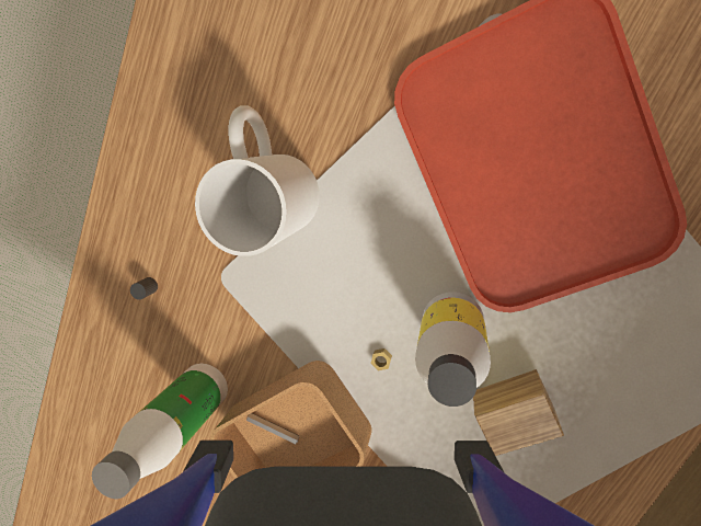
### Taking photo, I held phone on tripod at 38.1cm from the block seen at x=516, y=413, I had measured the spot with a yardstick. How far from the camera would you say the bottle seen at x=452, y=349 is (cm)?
approx. 32.3cm

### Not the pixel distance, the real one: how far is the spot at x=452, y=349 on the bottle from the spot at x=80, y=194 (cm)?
approx. 125.6cm

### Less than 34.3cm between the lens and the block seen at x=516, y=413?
no

